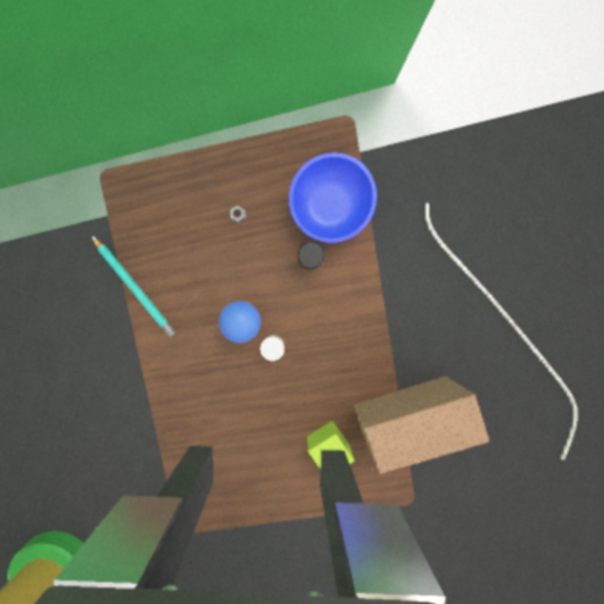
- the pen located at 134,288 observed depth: 0.32 m.
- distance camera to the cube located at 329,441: 0.31 m.
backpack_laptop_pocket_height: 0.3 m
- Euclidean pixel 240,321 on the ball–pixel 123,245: 0.15 m.
